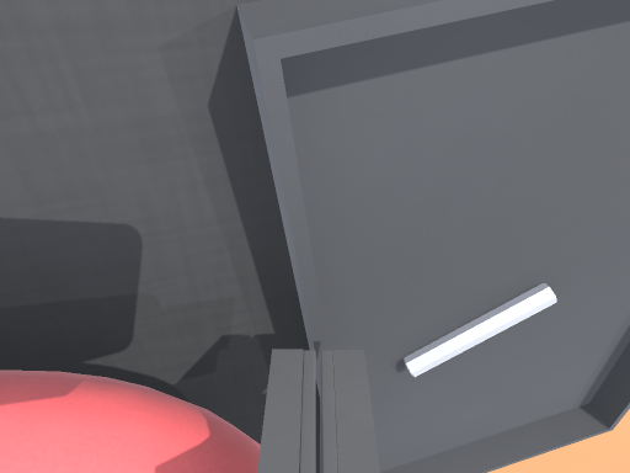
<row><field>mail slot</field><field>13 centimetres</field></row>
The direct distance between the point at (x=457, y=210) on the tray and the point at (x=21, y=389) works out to 9.4 centimetres.
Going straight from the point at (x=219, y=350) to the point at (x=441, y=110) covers 8.3 centimetres.
